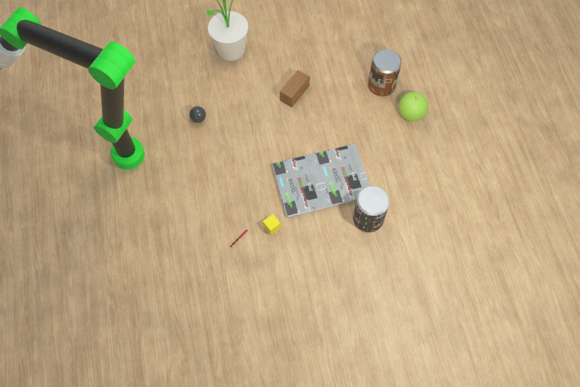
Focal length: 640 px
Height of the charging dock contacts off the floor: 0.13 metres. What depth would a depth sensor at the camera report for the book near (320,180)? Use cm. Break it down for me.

Physical span ≈ 21.5 cm
Edge pixels: (279, 190), (363, 169)
Span in the image = √((363 - 279)² + (190 - 169)²) = 87 px
Depth = focal length · physical span / span in the image = 640 · 21.5 / 87 = 158.2 cm
